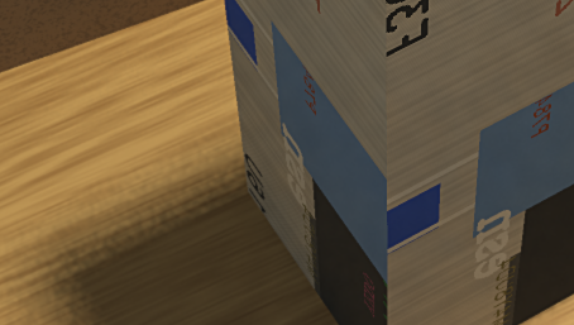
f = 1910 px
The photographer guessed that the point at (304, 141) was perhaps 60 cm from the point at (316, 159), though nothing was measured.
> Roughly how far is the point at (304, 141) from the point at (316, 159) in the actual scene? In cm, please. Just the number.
0.6
